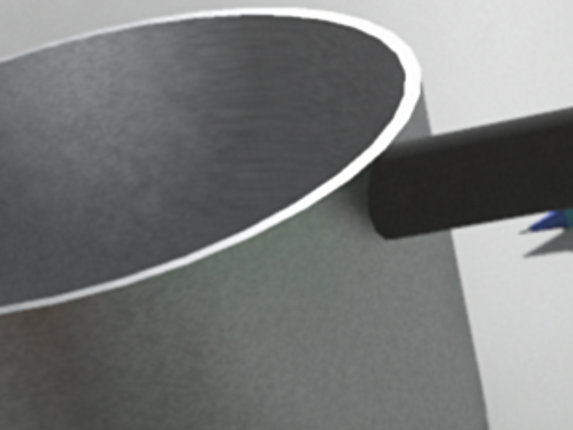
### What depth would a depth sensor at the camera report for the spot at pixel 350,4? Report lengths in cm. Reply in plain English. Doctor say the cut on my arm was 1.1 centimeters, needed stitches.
Relative to the camera, the spot at pixel 350,4 sits at a depth of 89 centimeters.

